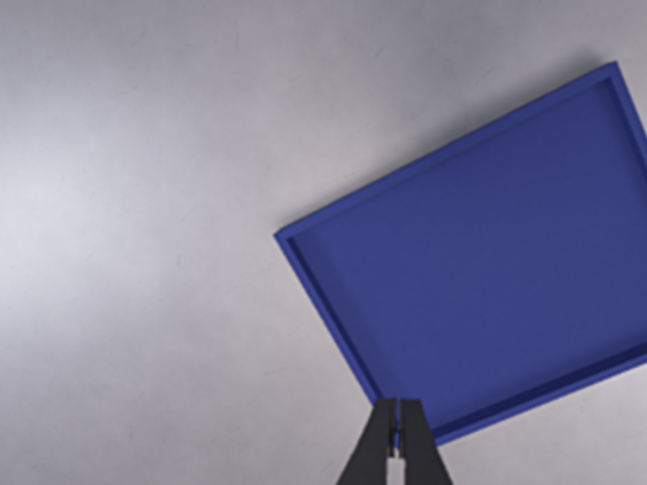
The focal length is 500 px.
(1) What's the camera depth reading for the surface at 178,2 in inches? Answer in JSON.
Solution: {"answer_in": 12.8}
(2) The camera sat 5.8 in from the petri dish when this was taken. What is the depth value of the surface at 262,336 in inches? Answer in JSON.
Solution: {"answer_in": 14.9}
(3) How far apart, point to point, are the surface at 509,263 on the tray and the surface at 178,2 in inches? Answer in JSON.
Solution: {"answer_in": 10.7}
